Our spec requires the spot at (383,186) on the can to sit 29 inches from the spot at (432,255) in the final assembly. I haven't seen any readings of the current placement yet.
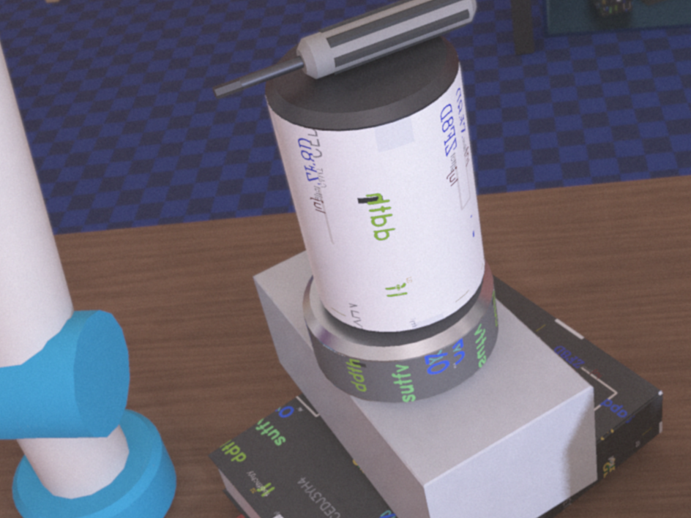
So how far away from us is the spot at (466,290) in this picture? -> 17.3 inches
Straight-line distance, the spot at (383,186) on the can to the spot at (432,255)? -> 1.7 inches
